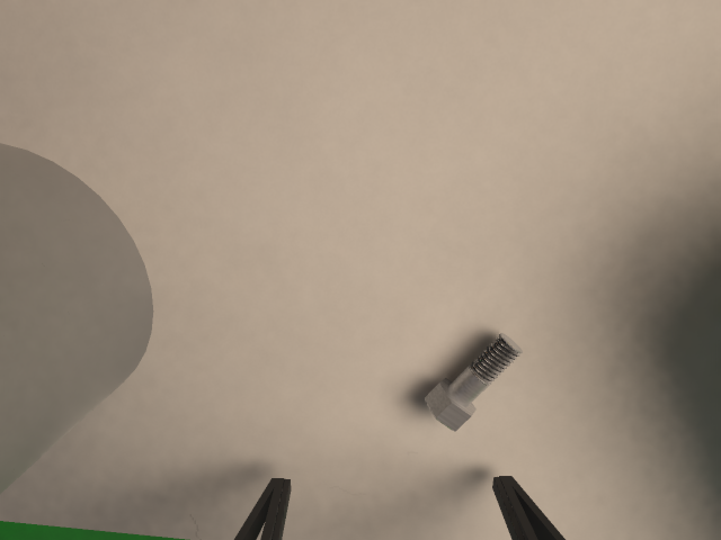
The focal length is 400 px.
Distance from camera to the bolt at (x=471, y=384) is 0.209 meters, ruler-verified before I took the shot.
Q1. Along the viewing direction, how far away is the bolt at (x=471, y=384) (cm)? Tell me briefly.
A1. That's given as 20.9 cm.

